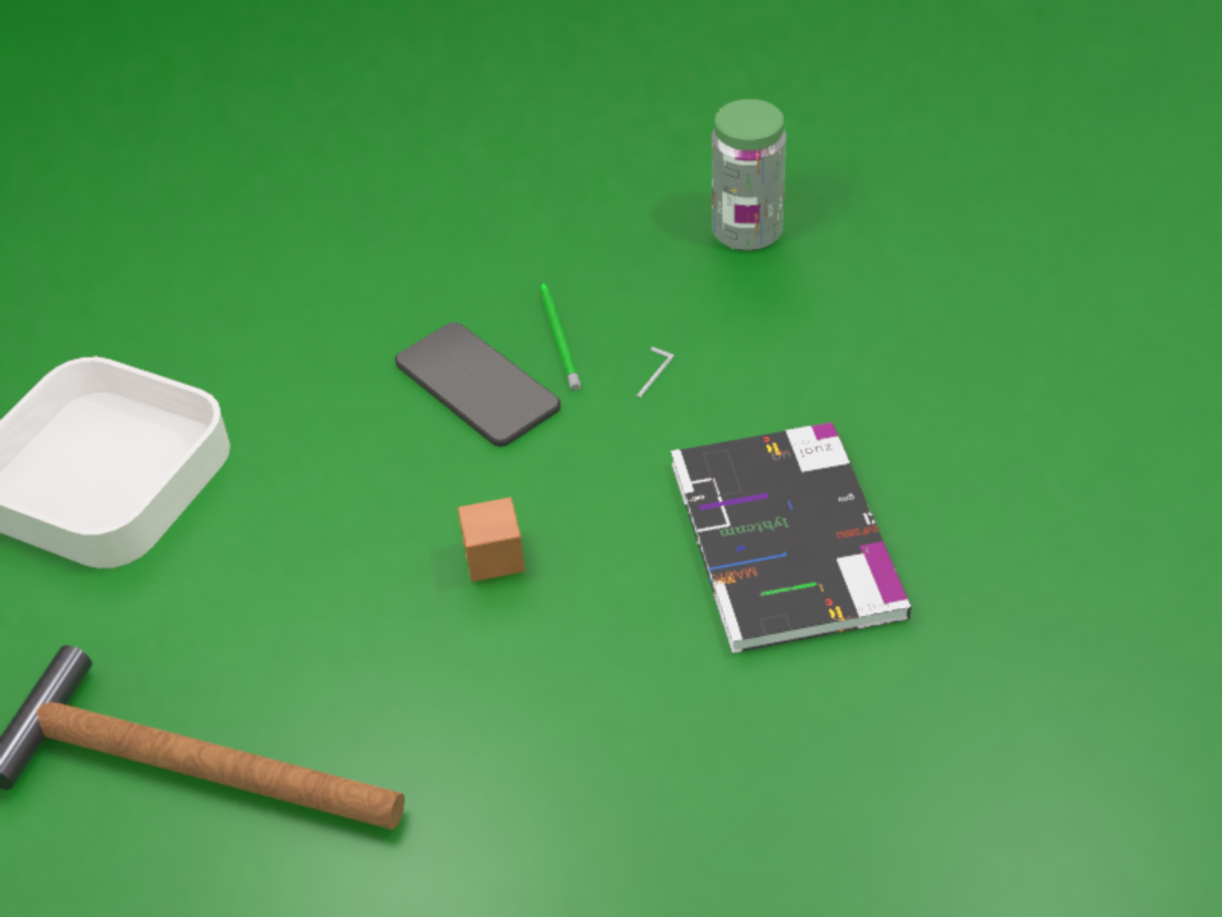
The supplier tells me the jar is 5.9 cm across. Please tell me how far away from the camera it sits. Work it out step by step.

Physical size ~ 5.9 cm (given)
Endpoints: (712, 174), (784, 174)
Size in pixels = 784 - 712 = 72 px
Focal length ~ 1690 px
Depth = focal length * physical size / size in pixels = 1690 * 5.9 / 72 = 138.5 cm
